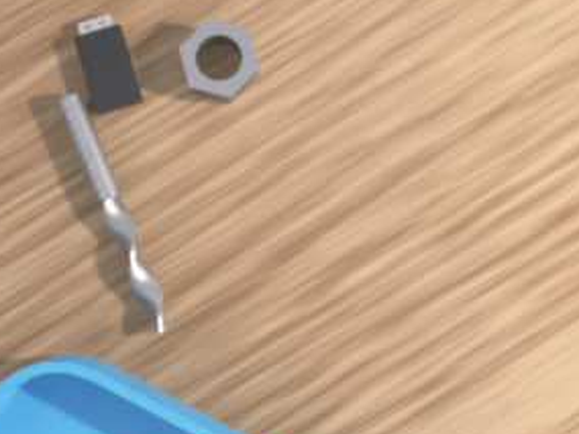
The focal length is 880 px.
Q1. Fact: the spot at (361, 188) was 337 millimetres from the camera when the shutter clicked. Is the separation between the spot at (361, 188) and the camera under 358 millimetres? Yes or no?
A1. Yes.

